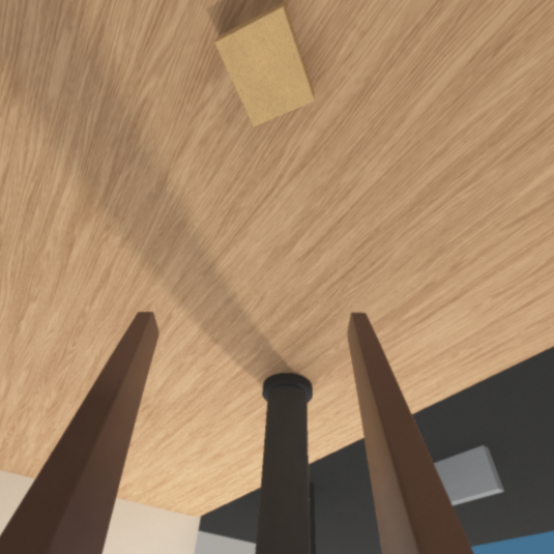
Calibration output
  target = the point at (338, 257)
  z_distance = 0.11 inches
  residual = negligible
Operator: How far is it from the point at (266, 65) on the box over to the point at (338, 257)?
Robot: Around 9.1 inches.
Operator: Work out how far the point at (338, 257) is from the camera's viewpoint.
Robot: About 18 inches, going by the photo. Is 0.11 inches a typo?
